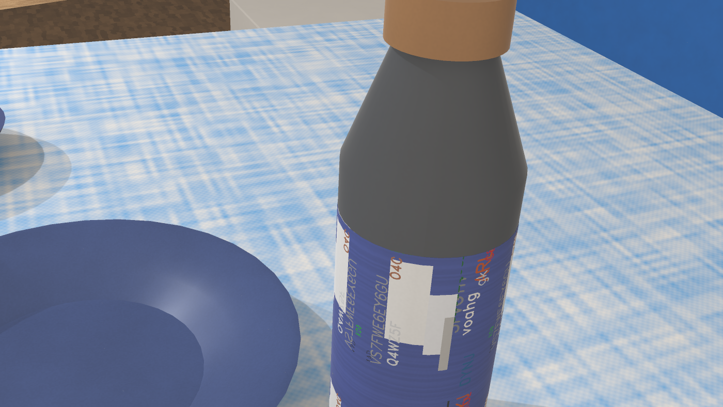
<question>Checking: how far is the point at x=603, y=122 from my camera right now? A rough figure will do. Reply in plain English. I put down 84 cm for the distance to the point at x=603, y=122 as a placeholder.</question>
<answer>The camera depth at the point at x=603, y=122 is 48 cm.</answer>
